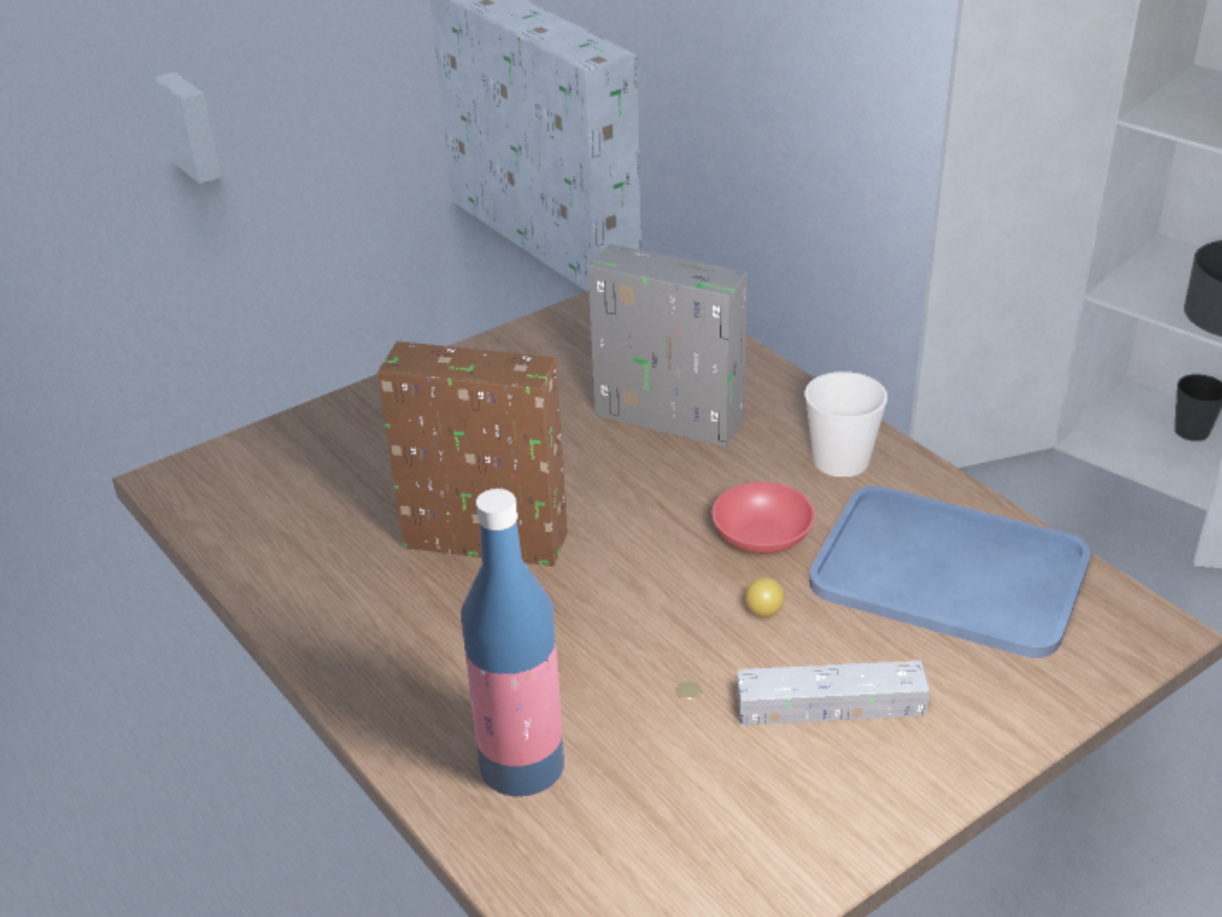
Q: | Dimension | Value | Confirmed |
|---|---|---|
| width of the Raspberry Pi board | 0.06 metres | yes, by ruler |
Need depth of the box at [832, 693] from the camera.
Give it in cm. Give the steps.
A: Physical size ~ 4.9 cm
Edge pixels: (831, 664), (834, 718)
Apparent size = sqrt((834 - 831)**2 + (718 - 664)**2) = 54 px
Focal length ~ 1520 px
Depth = focal length * physical size / apparent size = 1520 * 4.9 / 54 = 137.9 cm
